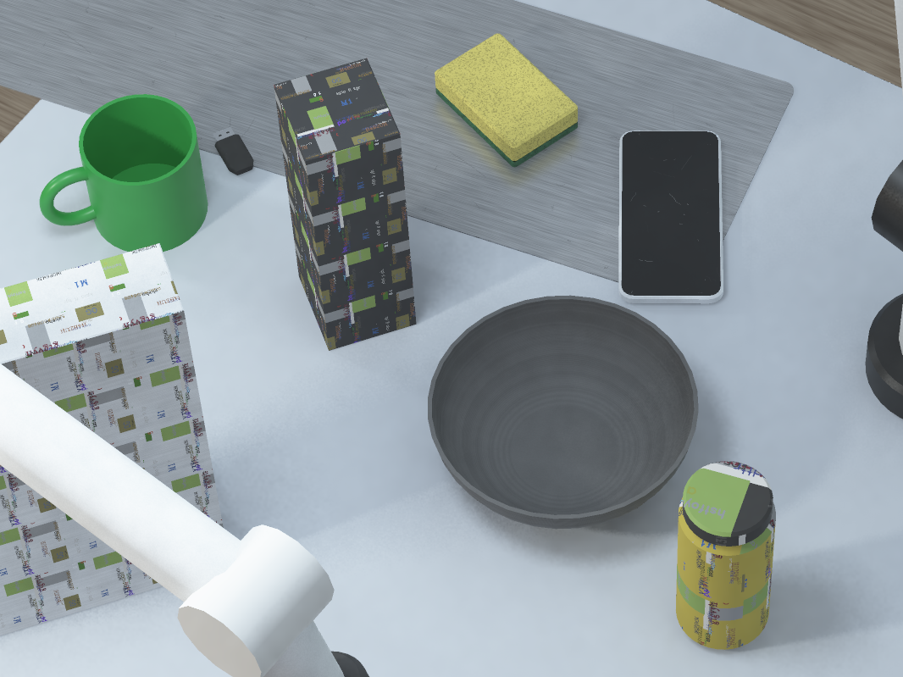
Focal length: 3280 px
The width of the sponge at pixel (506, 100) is 0.07 metres.
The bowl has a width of 0.18 metres.
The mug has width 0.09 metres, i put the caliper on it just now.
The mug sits 2.22 metres from the camera.
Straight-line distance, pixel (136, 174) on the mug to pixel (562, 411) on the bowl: 0.35 metres.
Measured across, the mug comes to 0.09 metres.
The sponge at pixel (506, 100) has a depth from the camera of 2.23 metres.
